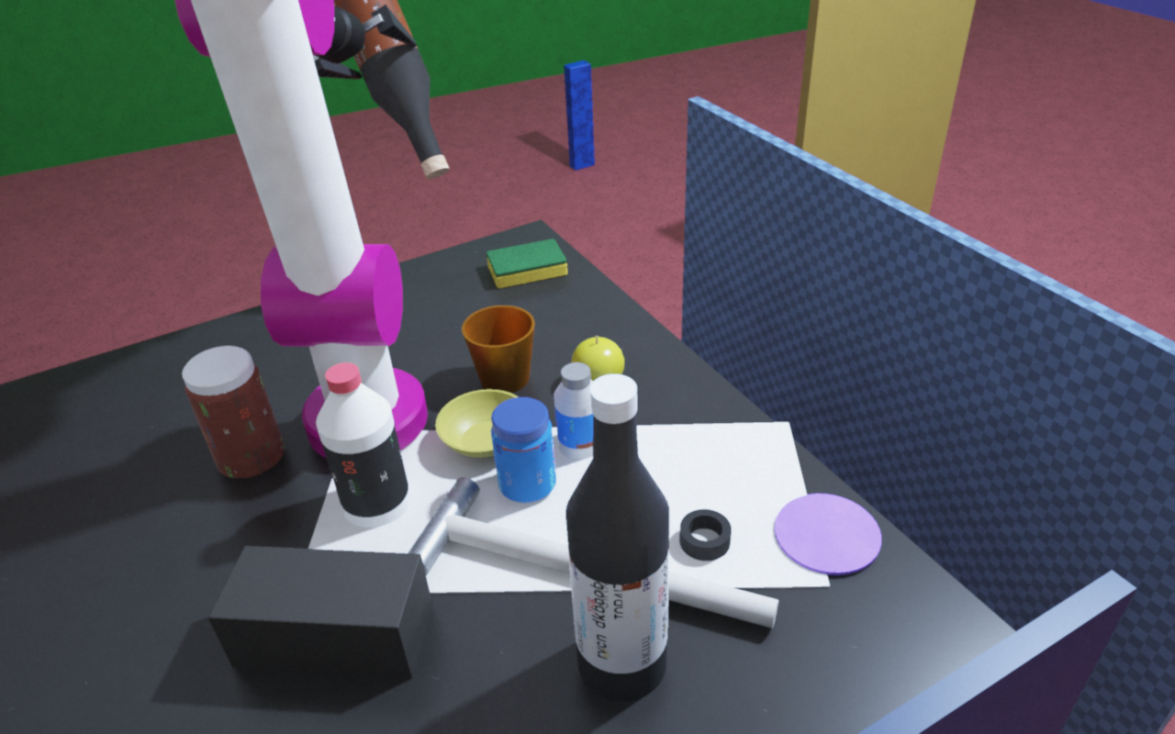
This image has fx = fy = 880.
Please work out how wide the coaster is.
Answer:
9.8 centimeters
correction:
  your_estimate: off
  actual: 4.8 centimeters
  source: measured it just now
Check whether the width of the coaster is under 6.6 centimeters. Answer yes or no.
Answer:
yes
